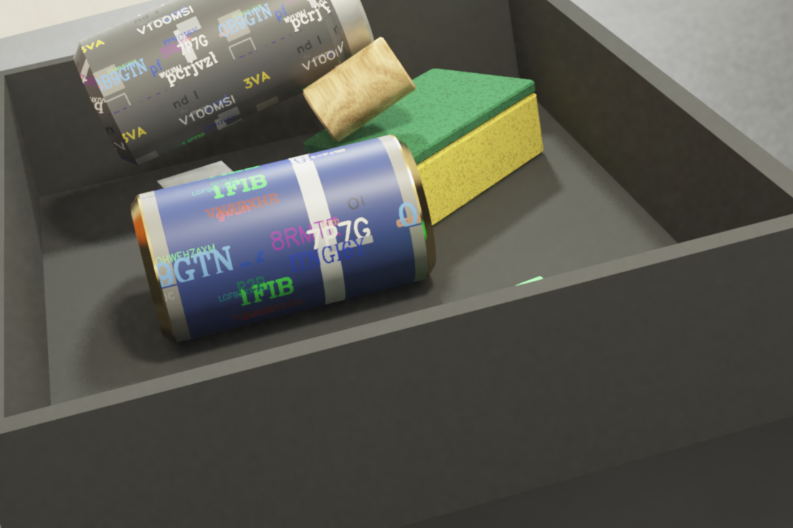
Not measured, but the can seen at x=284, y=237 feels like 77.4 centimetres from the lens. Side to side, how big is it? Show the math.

Distance ≈ 67.8 cm
Edges: (268, 164), (304, 309)
Size in pixels = sqrt((304 - 268)^2 + (309 - 164)^2) = 149 px
Focal length ≈ 1580 px
Actual size = distance * size in pixels / focal length = 67.8 * 149 / 1580 = 6.4 cm
